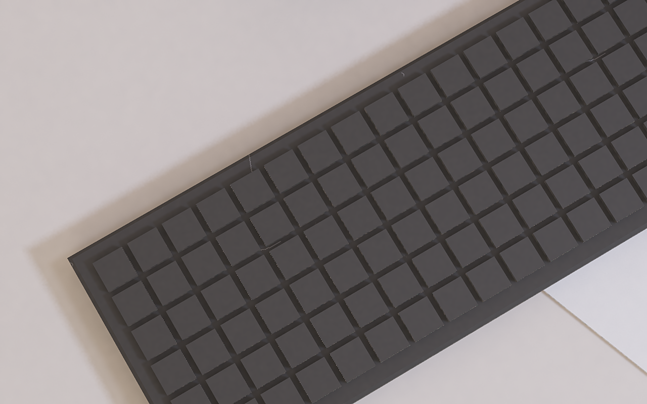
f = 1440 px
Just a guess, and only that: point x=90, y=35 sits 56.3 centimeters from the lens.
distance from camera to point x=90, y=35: 73.3 centimeters.
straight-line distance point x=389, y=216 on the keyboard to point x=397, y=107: 5.5 centimeters.
